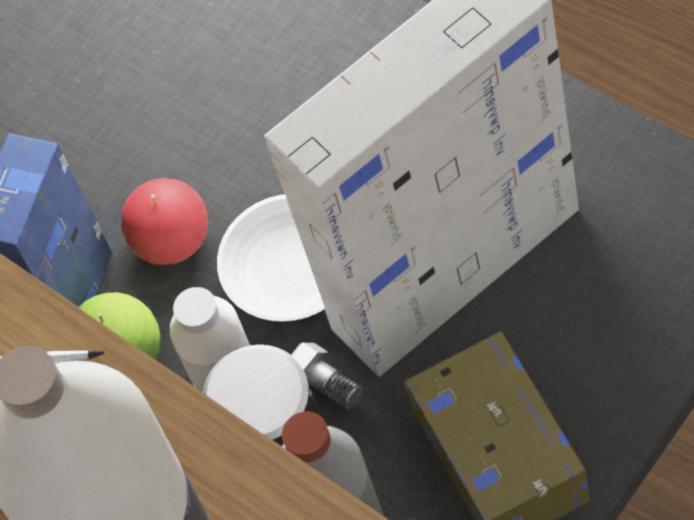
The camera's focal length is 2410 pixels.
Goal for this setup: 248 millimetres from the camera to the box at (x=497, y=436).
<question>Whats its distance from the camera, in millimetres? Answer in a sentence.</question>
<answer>The range from the camera to the box at (x=497, y=436) is 1663 millimetres.</answer>
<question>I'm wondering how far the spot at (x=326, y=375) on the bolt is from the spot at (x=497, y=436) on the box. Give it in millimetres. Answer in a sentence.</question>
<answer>Between the spot at (x=497, y=436) on the box and the spot at (x=326, y=375) on the bolt, the distance is 147 millimetres.</answer>
